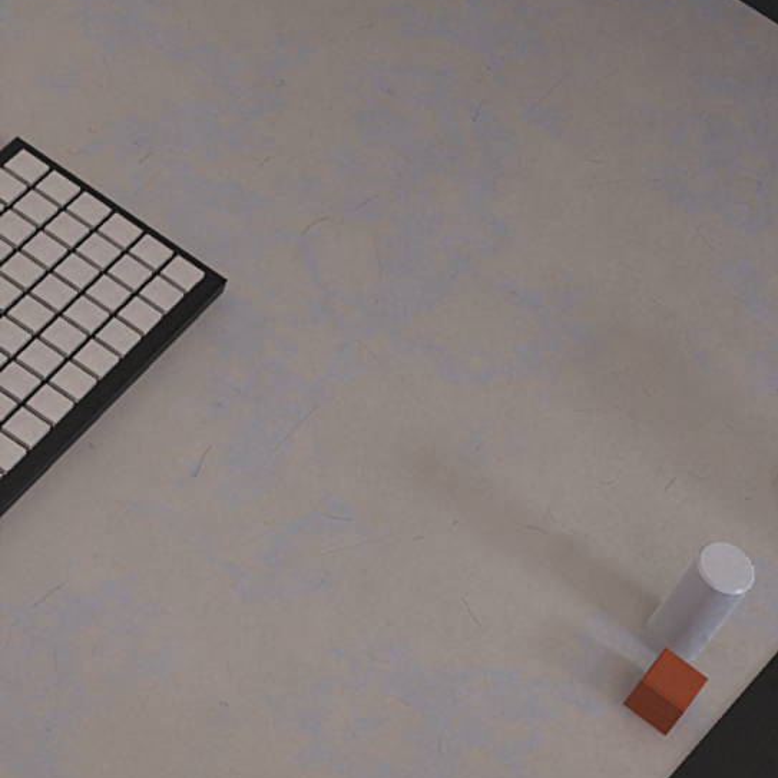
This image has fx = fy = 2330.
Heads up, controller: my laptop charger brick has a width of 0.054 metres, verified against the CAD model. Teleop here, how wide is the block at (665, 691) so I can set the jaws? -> ~0.025 metres.
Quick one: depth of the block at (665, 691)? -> ~1.116 metres.
